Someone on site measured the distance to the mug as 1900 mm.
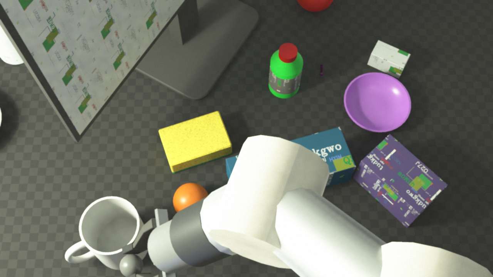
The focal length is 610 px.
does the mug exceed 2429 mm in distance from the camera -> No
